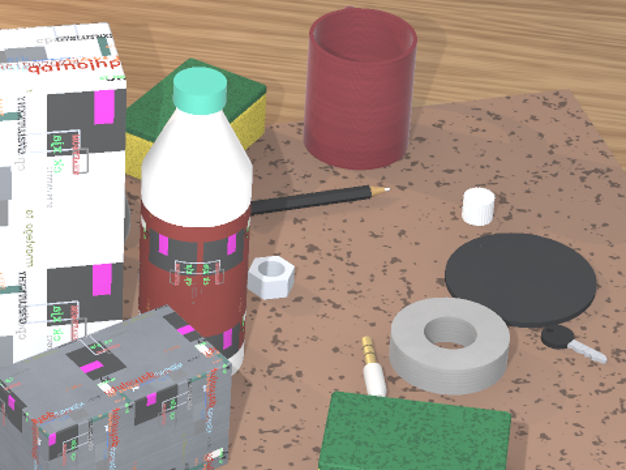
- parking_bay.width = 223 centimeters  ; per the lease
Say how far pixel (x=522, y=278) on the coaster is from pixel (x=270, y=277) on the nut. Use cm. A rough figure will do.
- about 16 centimeters
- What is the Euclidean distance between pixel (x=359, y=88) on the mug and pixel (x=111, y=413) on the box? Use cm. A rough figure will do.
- about 38 centimeters
